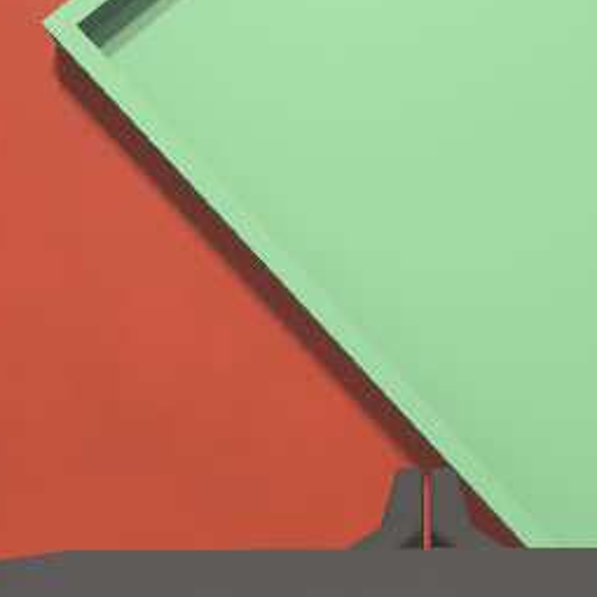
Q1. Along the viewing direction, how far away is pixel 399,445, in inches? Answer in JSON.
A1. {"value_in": 9}

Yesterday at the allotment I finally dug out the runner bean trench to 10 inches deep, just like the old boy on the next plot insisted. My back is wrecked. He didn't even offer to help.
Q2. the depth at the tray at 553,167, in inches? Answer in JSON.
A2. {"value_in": 9.1}

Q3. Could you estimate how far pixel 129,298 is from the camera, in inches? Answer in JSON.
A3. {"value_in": 9.2}

